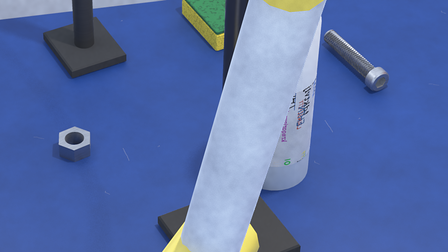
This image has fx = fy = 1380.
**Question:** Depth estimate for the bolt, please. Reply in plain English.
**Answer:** Depth: 1.86 m.

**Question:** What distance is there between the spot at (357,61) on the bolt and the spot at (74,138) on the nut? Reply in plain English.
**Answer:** Roughly 0.4 m in a straight line.

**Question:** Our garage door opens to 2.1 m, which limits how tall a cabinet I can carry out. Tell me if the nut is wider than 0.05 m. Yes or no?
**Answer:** No

